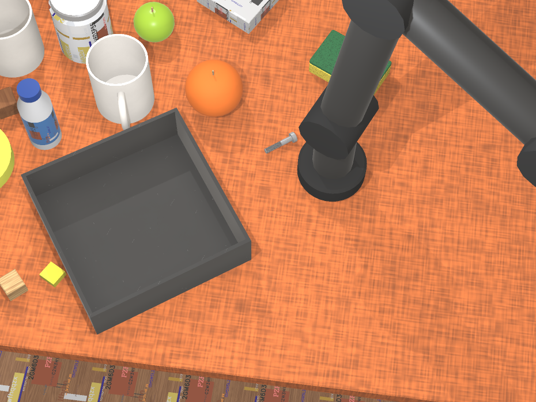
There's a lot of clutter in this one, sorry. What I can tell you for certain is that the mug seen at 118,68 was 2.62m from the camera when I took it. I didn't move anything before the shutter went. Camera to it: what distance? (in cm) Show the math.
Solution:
Distance from the camera = 262.0 cm, as given
Answer: 262.0 cm
